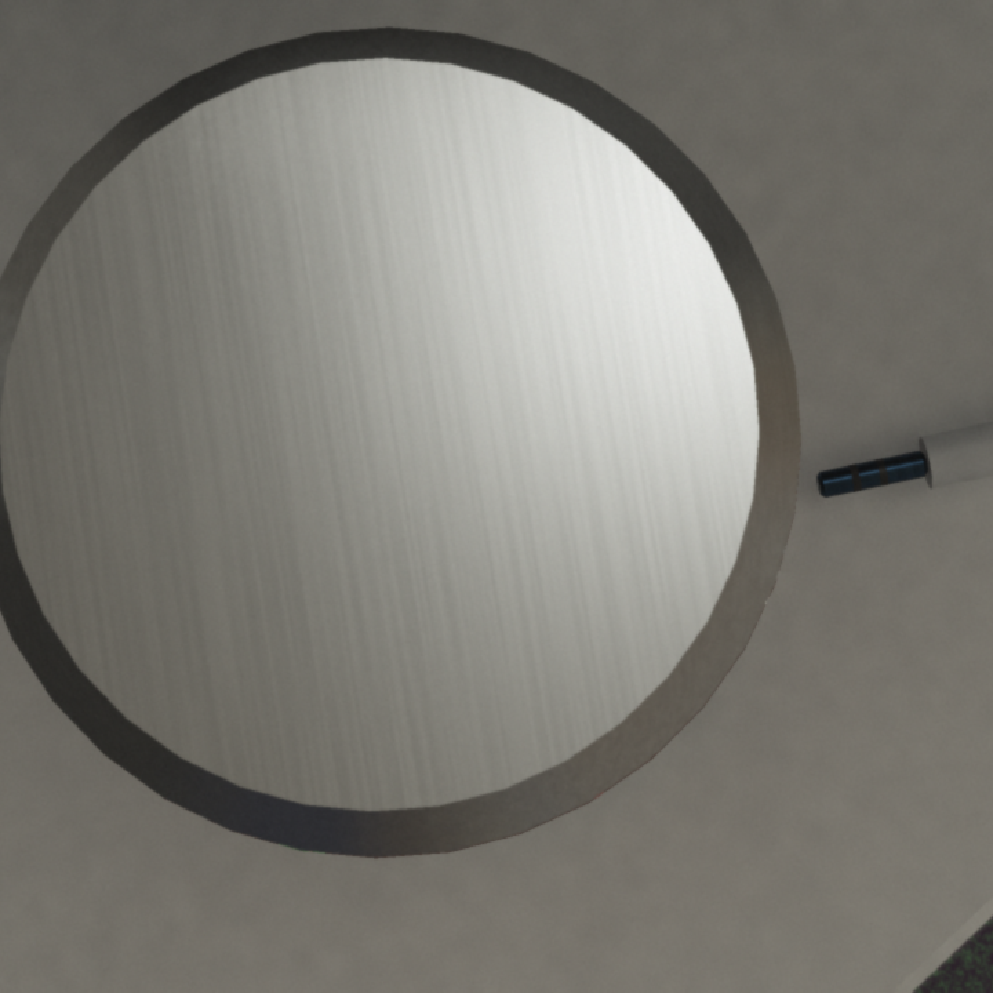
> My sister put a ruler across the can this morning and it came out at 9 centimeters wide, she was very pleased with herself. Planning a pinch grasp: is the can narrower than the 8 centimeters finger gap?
no
